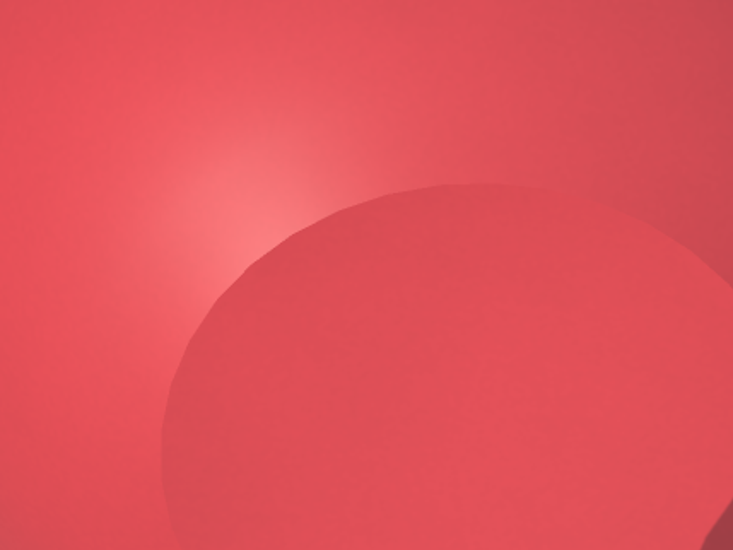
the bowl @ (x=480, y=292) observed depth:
44.1 cm
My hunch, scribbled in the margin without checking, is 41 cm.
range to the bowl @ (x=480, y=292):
44.1 cm
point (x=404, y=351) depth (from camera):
43.7 cm
